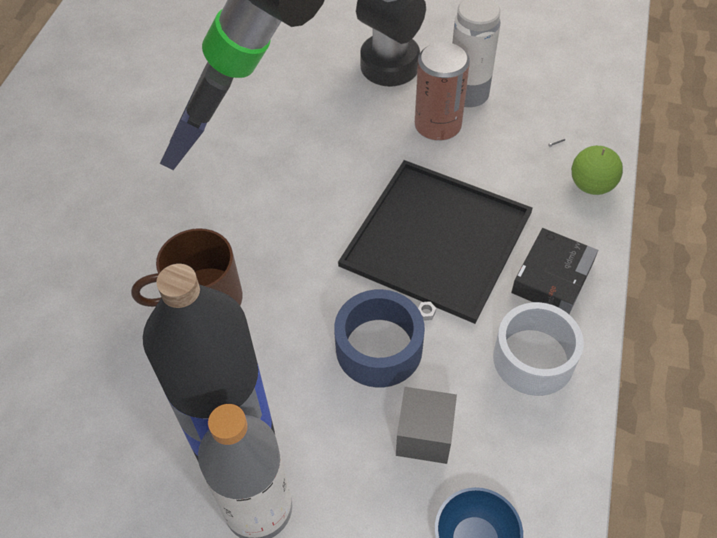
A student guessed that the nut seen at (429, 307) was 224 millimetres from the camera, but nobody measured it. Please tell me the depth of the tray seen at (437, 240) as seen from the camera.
The tray seen at (437, 240) sits 1013 millimetres from the camera.
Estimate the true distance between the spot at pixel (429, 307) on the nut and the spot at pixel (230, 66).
The 3D distance between the spot at pixel (429, 307) on the nut and the spot at pixel (230, 66) comes to 367 millimetres.
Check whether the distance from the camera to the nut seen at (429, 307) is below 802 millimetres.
no
